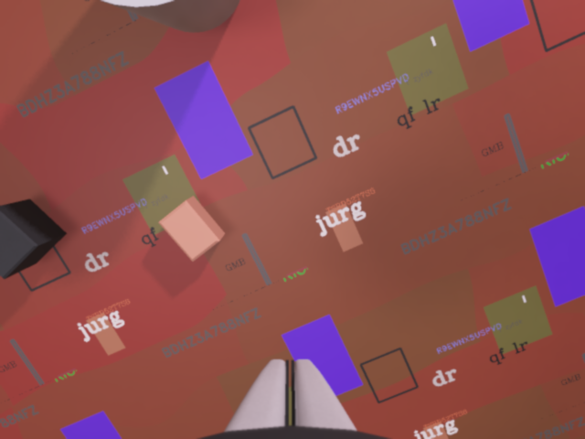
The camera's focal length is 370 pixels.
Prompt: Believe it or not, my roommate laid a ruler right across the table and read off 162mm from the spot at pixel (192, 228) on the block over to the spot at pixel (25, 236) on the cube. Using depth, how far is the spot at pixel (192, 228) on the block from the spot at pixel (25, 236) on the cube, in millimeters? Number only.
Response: 162

